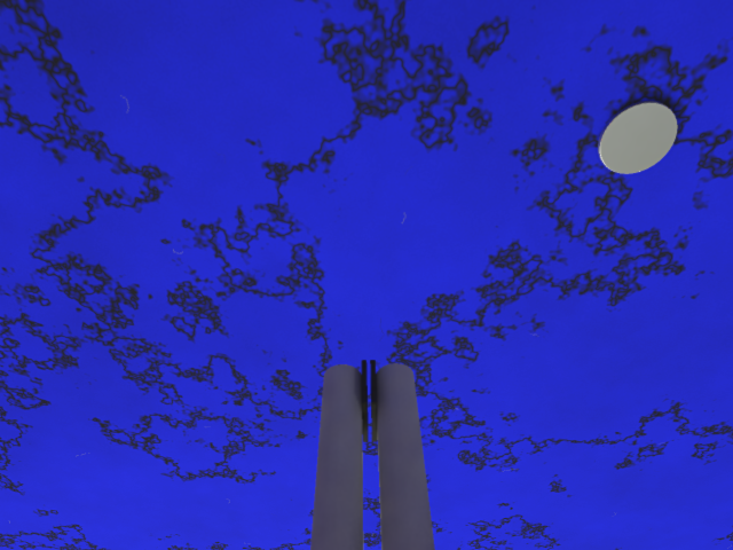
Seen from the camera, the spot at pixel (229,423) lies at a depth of 26 centimetres.
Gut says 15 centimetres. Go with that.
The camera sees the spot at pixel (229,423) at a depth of 26 centimetres.
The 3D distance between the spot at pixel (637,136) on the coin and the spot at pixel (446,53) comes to 7 centimetres.
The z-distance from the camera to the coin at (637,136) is 16 centimetres.
